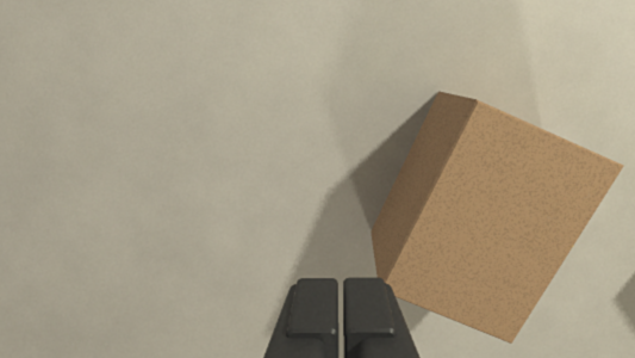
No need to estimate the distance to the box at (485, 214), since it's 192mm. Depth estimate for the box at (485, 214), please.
192mm
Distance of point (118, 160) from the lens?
285mm
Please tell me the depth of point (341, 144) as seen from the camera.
270mm
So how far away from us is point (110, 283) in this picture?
312mm
